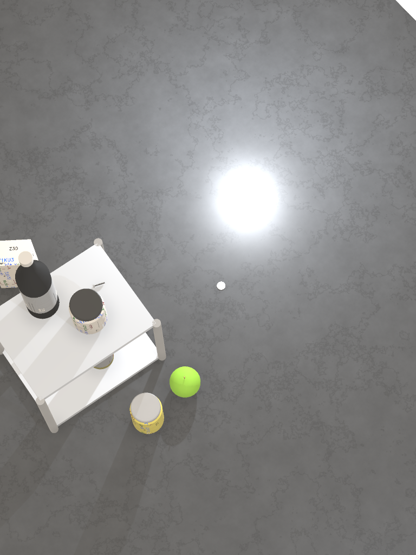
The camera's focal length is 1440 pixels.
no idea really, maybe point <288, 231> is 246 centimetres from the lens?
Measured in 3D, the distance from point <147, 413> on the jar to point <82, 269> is 37 centimetres.
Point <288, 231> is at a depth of 366 centimetres.
